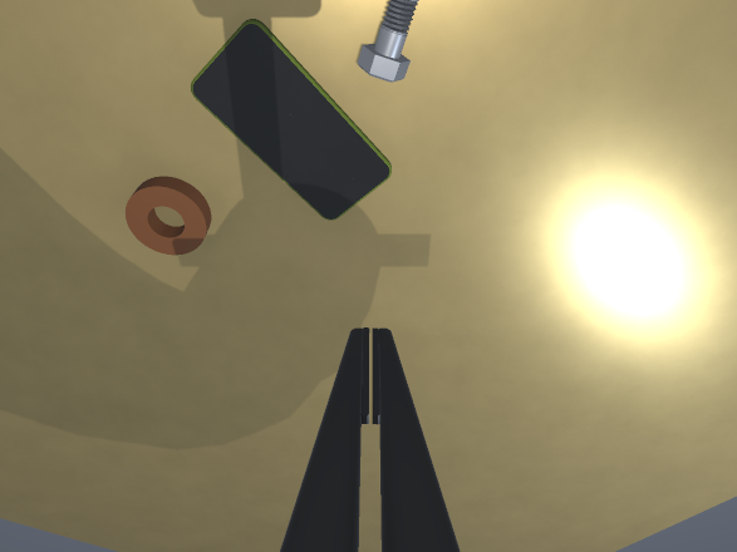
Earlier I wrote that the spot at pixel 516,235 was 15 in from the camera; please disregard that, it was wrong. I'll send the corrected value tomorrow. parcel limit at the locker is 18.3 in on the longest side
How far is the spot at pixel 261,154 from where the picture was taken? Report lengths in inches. 16.6 in.
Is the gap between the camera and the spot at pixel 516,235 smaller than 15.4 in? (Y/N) N.
